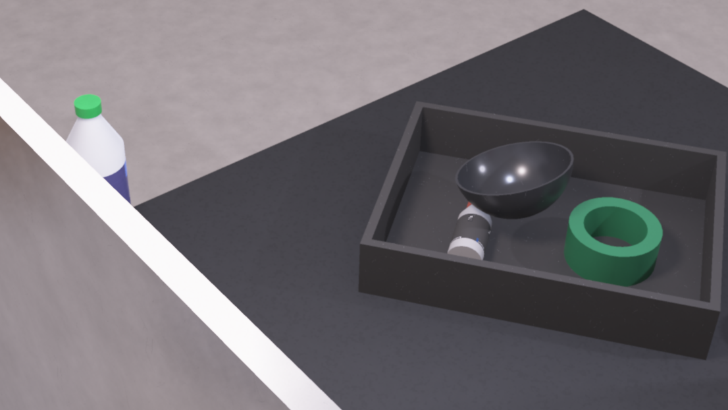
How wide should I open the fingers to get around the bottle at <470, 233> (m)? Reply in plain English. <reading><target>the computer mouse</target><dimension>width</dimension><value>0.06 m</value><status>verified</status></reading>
I'd estimate 0.04 m.
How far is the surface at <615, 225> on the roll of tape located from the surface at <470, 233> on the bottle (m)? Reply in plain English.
Just about 0.19 m.
